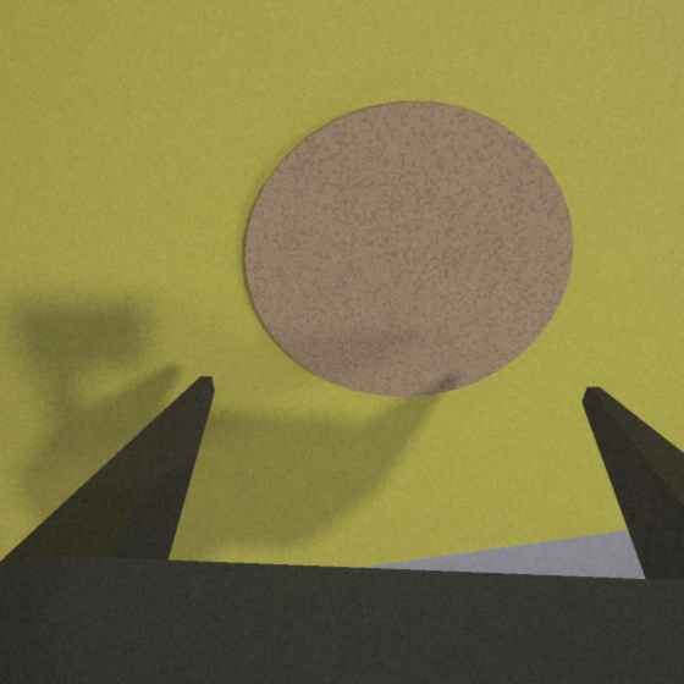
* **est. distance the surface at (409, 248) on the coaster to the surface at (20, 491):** 0.234 metres
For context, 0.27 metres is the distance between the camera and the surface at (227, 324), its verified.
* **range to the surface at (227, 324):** 0.27 metres
